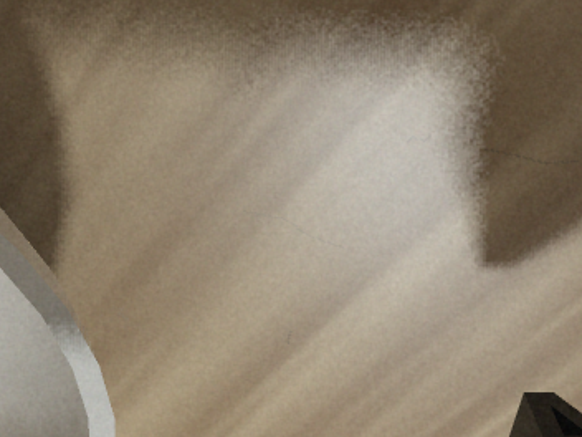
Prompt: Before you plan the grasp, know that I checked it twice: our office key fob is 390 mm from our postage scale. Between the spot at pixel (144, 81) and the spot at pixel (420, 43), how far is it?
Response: 32 mm

